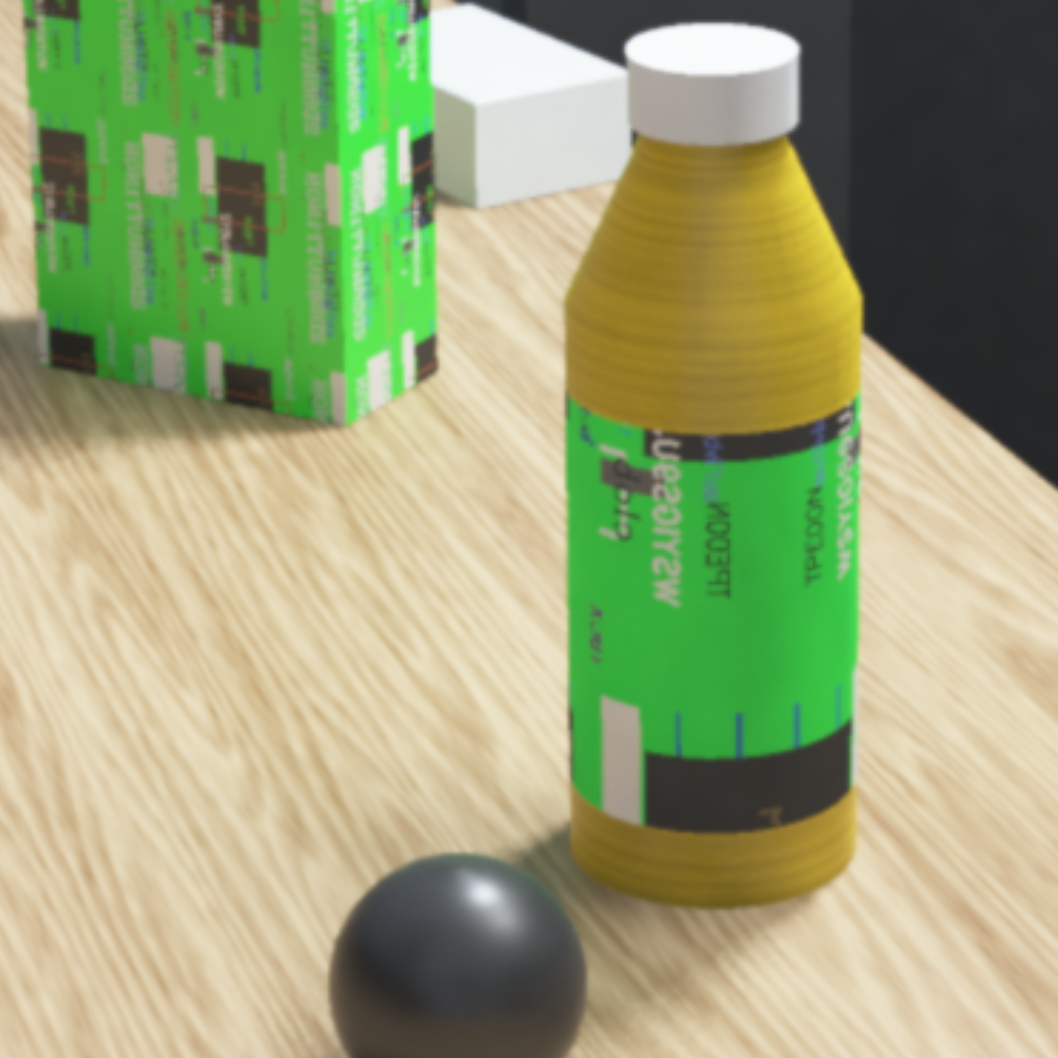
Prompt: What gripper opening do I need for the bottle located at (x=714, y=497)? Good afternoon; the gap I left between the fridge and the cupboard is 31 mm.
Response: 52 mm, roughly.

